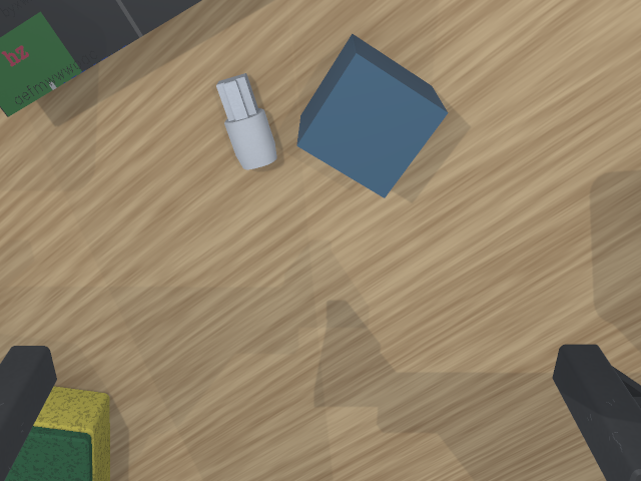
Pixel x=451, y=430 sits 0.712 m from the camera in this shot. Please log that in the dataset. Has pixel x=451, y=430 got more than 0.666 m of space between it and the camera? Yes
